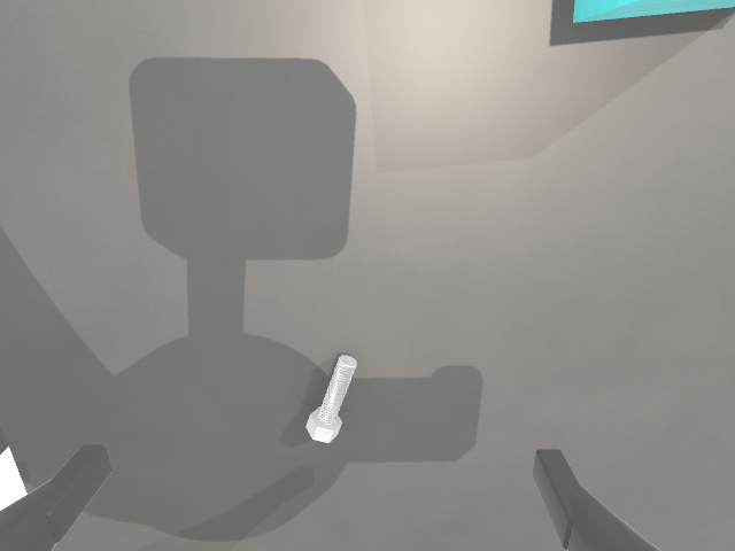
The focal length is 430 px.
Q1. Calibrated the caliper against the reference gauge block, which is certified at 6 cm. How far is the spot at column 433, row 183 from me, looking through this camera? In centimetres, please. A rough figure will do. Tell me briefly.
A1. 12 cm or so.

